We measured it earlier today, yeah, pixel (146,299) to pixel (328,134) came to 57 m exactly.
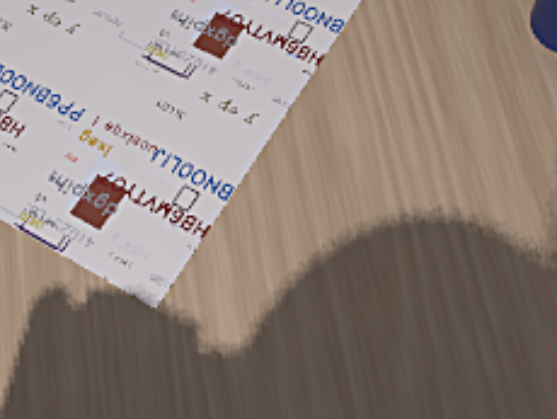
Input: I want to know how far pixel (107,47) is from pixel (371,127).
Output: 68 mm
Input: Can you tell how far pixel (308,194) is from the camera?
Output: 204 mm
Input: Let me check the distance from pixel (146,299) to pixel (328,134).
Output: Roughly 57 mm. The 57 m figure must have the wrong number or unit.
